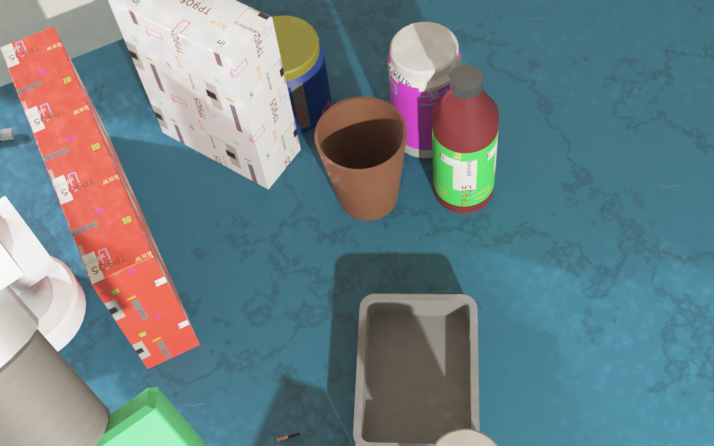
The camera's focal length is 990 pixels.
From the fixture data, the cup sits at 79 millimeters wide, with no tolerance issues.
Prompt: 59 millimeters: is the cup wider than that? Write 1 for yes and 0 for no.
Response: 1

